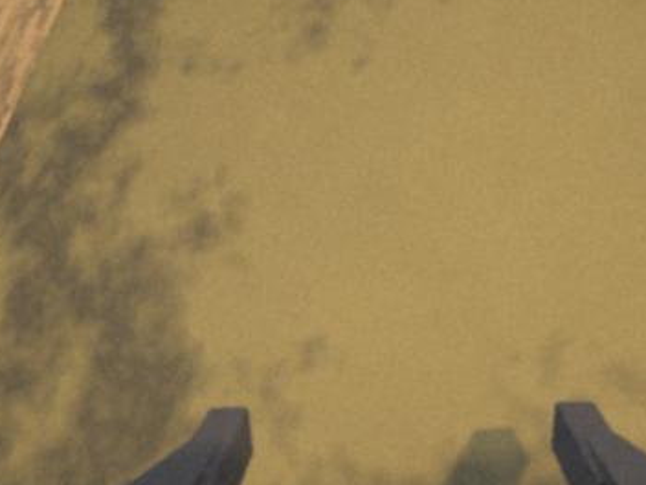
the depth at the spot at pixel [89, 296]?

Somewhere near 21.3 cm.

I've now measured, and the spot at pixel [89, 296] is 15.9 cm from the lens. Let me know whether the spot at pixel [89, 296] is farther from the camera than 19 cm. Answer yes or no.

no

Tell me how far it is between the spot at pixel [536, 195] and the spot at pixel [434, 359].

I get 3.9 cm.

